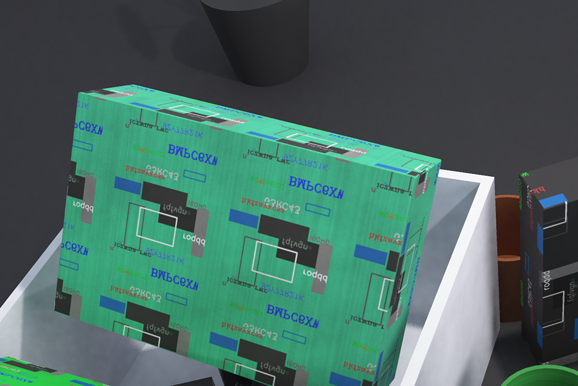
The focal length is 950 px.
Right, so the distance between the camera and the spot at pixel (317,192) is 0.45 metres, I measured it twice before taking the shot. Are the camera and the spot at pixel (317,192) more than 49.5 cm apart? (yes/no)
No.
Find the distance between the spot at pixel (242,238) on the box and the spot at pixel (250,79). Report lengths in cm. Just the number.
43.8
